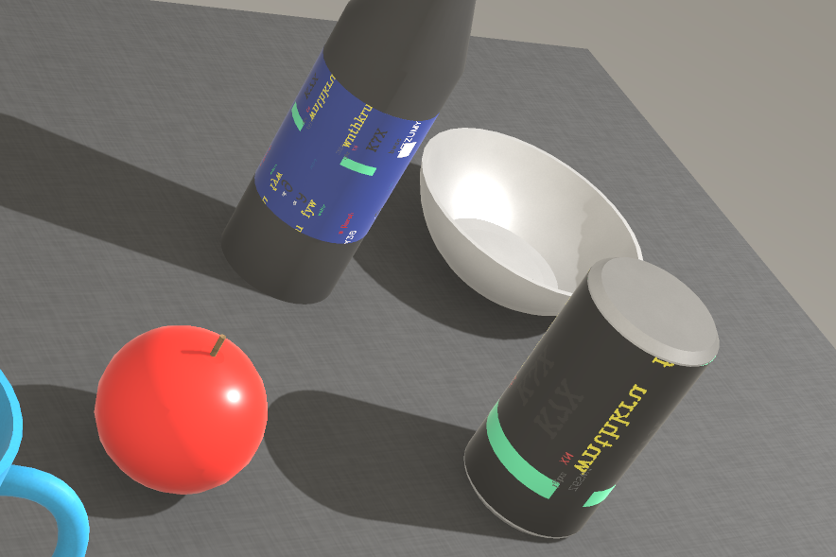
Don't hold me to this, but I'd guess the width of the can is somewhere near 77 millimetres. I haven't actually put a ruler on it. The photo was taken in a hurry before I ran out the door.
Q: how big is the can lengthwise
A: 133 millimetres
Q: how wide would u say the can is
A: 65 millimetres
